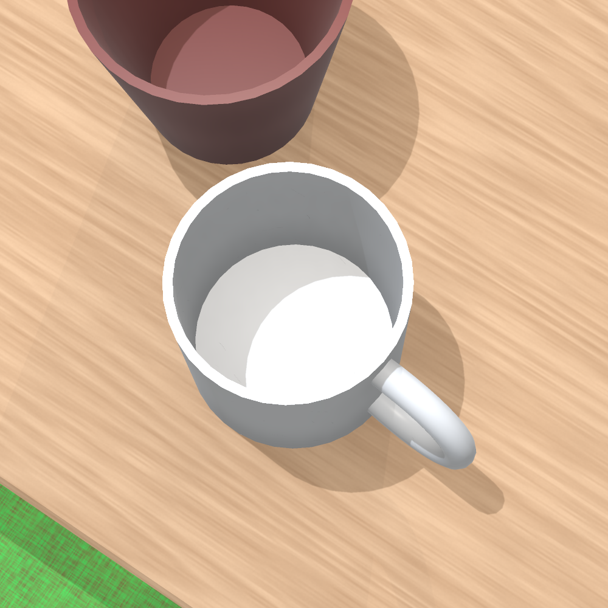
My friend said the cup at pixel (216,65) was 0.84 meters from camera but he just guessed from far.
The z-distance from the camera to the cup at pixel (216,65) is 0.551 meters.
